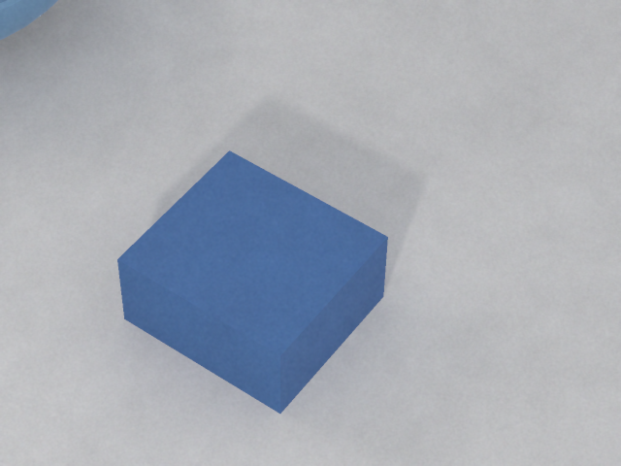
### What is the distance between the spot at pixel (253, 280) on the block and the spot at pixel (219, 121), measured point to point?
3.9 inches

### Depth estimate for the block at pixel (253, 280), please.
19.7 inches

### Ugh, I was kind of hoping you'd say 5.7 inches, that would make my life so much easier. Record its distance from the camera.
19.7 inches

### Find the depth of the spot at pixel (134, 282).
20 inches

